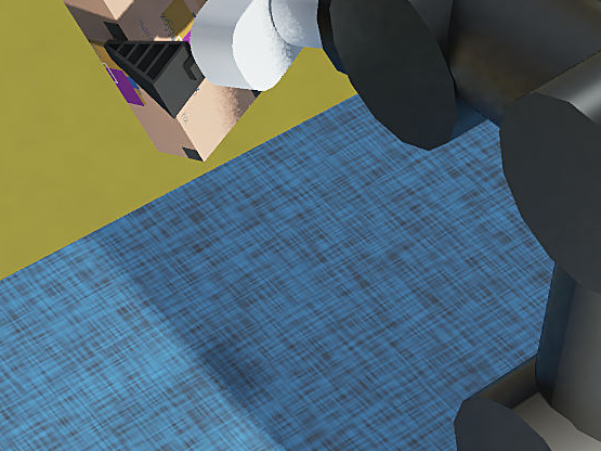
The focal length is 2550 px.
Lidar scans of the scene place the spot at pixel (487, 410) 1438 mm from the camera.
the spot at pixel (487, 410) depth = 1438 mm
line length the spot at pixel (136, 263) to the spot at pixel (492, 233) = 264 mm
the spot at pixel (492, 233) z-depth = 1894 mm
